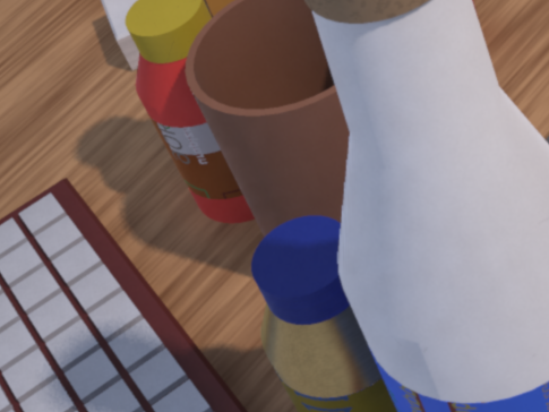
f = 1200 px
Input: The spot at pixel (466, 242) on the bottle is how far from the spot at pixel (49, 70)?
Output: Looks like 16.2 inches.
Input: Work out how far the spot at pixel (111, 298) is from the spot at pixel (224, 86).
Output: Approximately 3.8 inches.
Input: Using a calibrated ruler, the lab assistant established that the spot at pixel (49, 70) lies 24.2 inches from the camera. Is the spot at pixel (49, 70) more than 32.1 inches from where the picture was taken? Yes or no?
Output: no
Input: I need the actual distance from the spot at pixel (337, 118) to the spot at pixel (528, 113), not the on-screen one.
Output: It comes to 5.1 inches.
